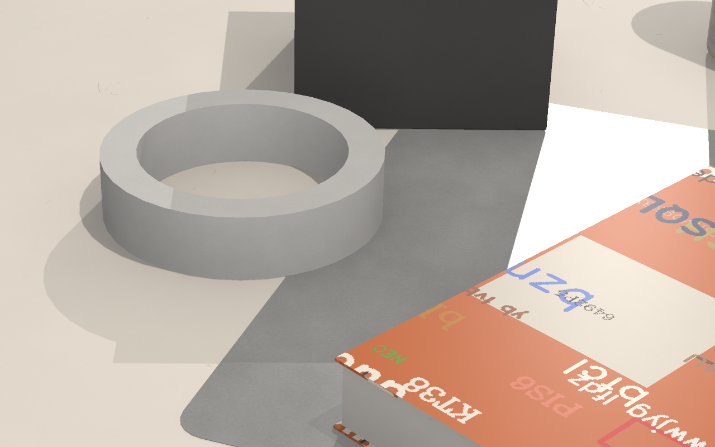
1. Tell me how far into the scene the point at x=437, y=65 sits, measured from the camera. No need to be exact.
~26 in.
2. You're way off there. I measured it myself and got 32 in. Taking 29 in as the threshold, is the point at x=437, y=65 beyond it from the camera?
Yes.
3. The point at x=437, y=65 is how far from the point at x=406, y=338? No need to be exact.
~9 in.
